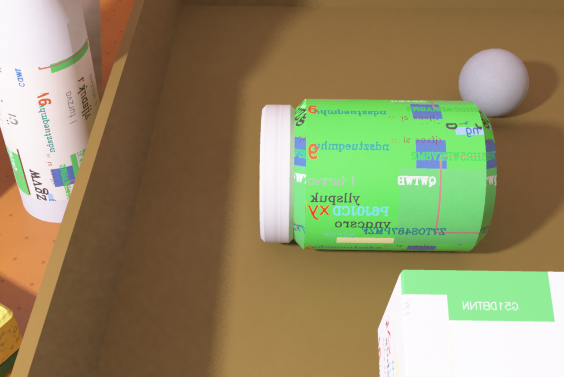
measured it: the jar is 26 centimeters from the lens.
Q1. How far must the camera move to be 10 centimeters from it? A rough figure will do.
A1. 16 centimeters

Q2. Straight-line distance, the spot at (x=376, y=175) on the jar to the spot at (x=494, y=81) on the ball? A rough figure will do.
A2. 11 centimeters

